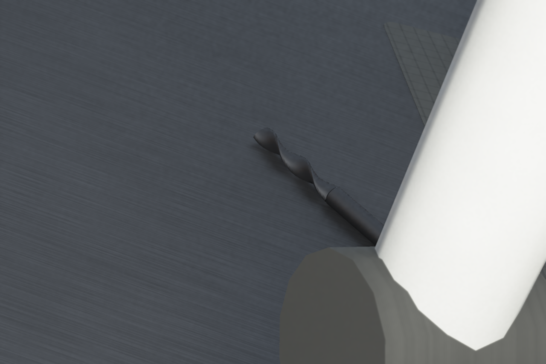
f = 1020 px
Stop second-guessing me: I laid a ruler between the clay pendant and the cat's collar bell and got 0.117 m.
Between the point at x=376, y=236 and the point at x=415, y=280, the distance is 0.276 m.
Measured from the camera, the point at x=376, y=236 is 0.525 m away.
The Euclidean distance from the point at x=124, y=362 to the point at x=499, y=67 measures 0.236 m.
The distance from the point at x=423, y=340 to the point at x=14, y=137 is 0.317 m.
